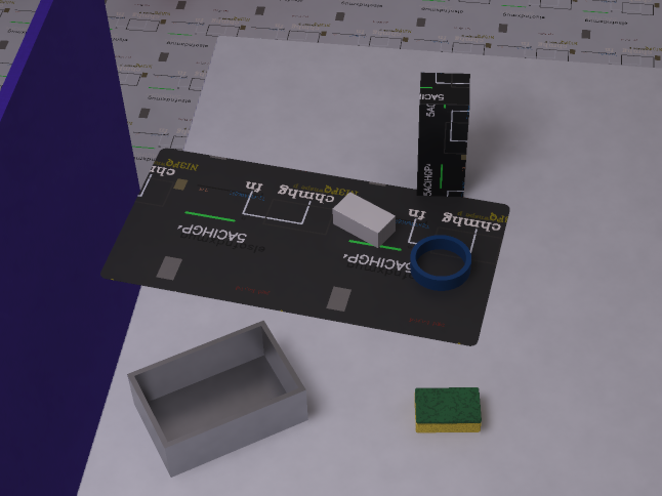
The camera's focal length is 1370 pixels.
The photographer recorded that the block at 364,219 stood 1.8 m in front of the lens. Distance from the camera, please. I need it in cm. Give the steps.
Distance from the camera = 180.0 cm (your figure)
So the depth is 180.0 cm.
